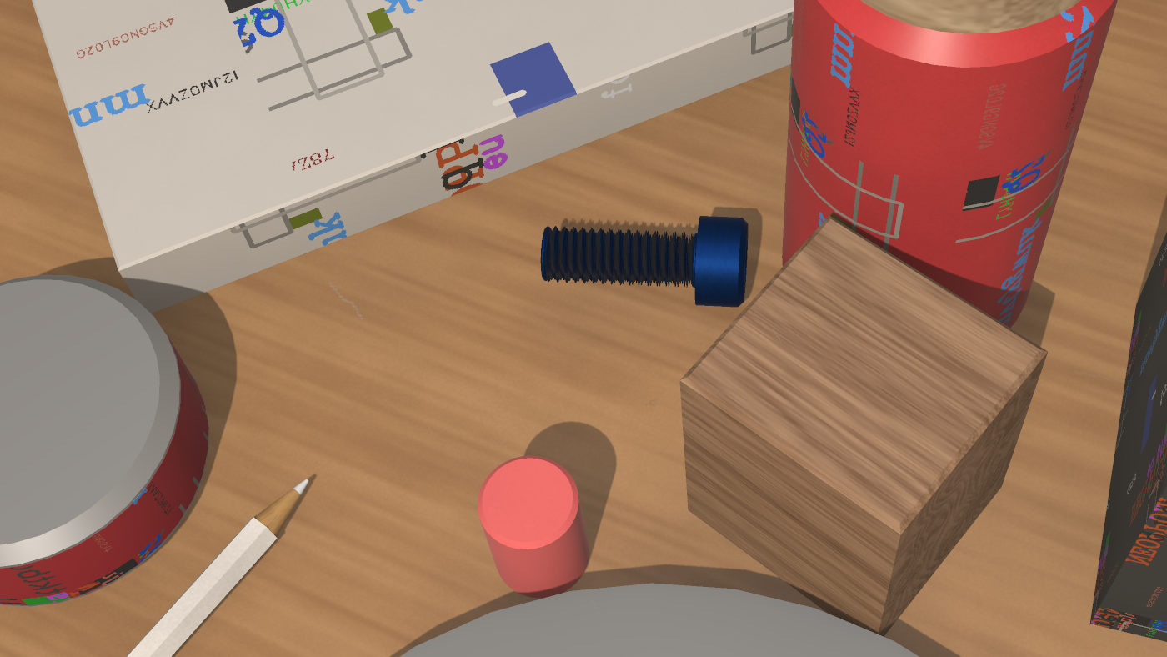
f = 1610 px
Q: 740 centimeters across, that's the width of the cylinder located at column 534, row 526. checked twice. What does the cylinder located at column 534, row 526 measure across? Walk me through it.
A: 740 centimeters can't be right, so I'll go by the picture.
Distance ≈ 38.7 cm
Endpoints: (487, 538), (582, 514)
Apparent size = √((582 − 487)² + (538 − 514)²) = 98 px
Physical size = distance × apparent size / focal length = 38.7 × 98 / 1610 = 2.4 cm
